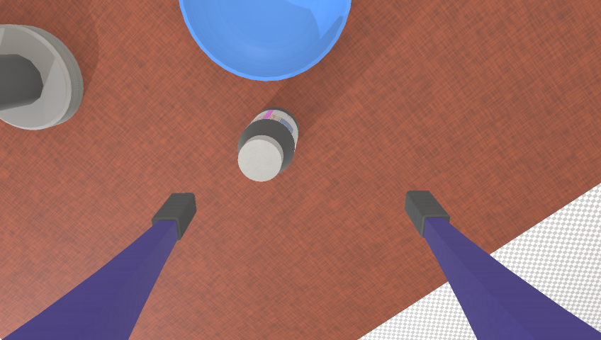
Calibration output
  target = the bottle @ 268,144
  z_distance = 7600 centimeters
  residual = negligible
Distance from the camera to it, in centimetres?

It looks closer to 24.3 centimeters, so I'd double-check that 7600 centimeters.

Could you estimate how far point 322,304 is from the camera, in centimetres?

39.8 centimeters

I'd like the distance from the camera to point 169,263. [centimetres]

39.1 centimeters

